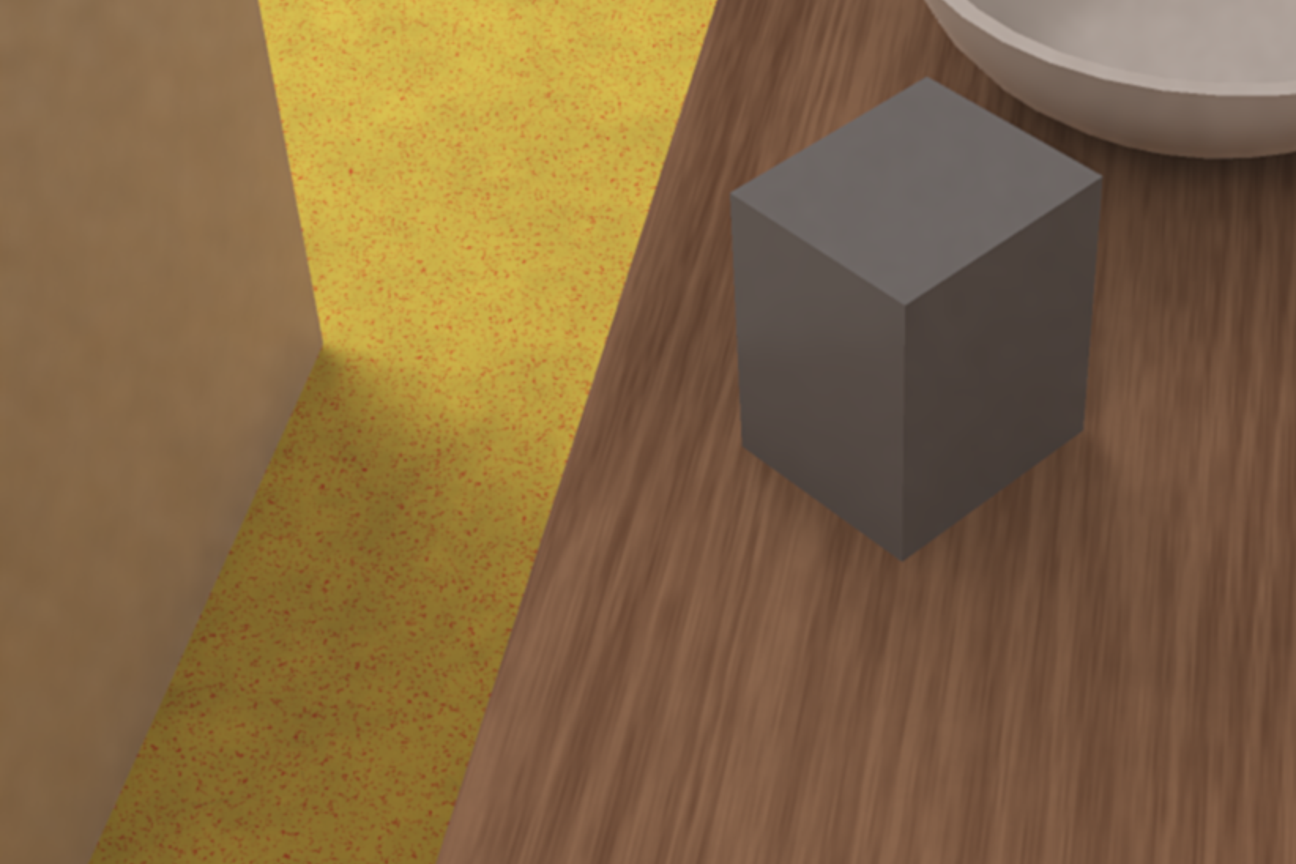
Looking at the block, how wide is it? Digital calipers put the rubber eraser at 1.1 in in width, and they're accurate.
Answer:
1.8 in
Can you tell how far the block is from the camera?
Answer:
11.7 in
